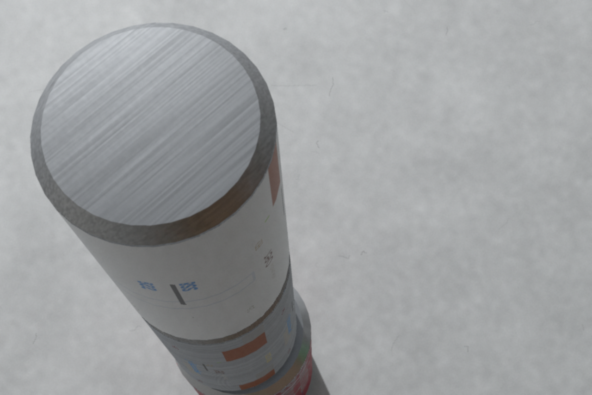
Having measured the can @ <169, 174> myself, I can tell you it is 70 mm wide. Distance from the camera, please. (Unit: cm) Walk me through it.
Actual size ≈ 7.0 cm (given)
Edge pixels: (87, 249), (273, 101)
Size in the image = √((273 − 87)² + (249 − 101)²) = 238 px
Focal length ≈ 880 px
Distance from the camera = focal length × actual size ÷ size in the image = 880 × 7.0 ÷ 238 = 25.9 cm
